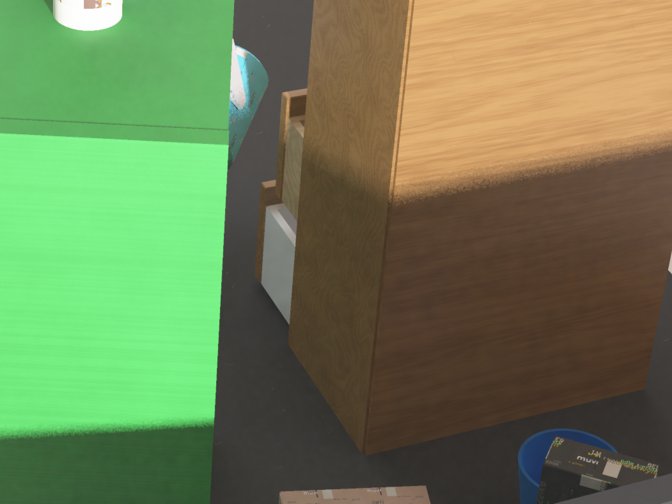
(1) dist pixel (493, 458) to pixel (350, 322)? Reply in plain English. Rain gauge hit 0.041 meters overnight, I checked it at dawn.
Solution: From pixel (493, 458) to pixel (350, 322) it is 0.19 meters.
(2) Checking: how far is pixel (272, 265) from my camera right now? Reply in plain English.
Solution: The camera sees pixel (272, 265) at a depth of 2.11 meters.
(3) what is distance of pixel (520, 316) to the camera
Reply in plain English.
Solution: The depth of pixel (520, 316) is 1.93 meters.
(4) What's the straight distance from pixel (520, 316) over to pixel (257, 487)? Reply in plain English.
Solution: The vector from pixel (520, 316) to pixel (257, 487) has a length of 0.28 meters.
